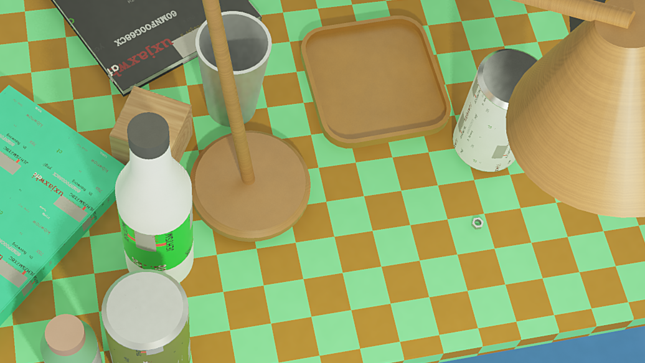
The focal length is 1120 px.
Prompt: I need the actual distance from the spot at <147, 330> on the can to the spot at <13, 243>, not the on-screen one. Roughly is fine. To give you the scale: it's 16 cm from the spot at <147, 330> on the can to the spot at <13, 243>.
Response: The straight-line distance between the spot at <147, 330> on the can and the spot at <13, 243> is 16 cm.

